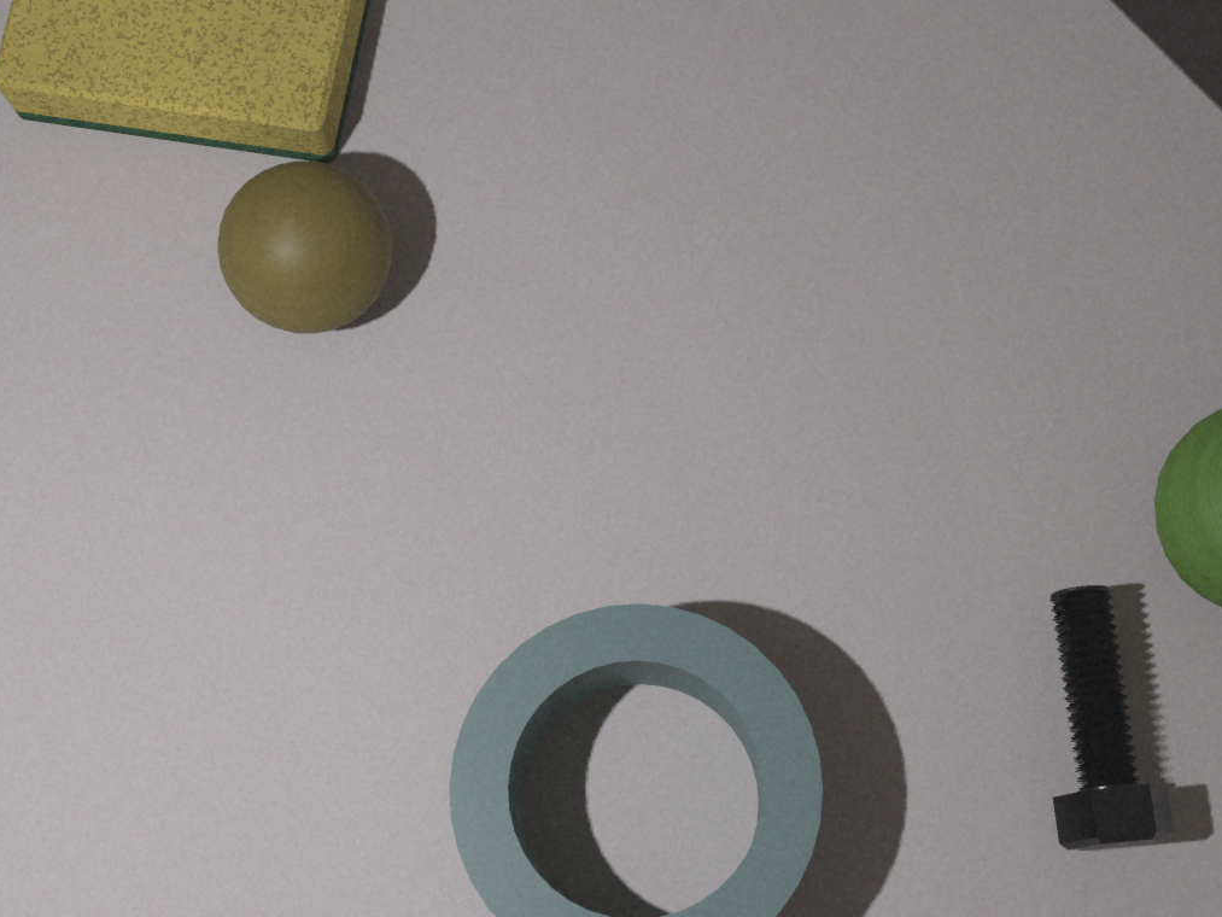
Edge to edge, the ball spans 55 mm.
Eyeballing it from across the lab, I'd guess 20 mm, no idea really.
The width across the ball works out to 55 mm.
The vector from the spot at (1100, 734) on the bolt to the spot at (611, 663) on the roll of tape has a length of 155 mm.
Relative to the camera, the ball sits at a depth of 645 mm.
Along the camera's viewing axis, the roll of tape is 616 mm out.
